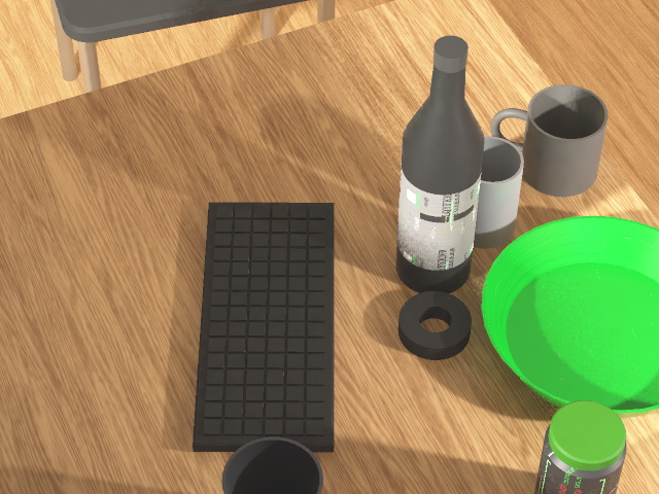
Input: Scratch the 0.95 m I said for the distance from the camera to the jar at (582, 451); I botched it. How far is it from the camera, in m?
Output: 1.39
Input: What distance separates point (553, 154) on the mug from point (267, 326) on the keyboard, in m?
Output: 0.35
